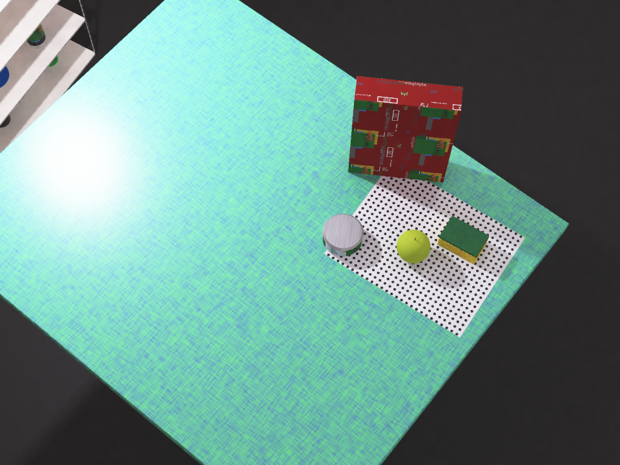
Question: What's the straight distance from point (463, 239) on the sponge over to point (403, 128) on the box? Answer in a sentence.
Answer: I'd say 0.27 m.

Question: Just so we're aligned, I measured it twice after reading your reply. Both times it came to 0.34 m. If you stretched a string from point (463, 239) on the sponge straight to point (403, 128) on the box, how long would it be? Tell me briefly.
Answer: Straight line: 0.34 m.

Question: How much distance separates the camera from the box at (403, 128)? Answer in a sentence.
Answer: The camera is 2.75 m from the box at (403, 128).

